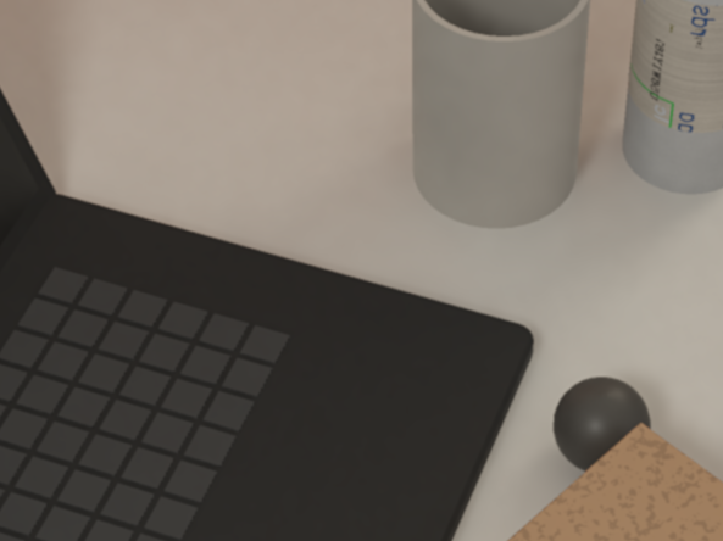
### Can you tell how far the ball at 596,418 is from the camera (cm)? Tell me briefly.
85 centimetres or so.

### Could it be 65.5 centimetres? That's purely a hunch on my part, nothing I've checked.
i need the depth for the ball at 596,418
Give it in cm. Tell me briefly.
Around 85 centimetres.

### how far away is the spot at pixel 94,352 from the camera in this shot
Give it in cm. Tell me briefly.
Approximately 91 centimetres.

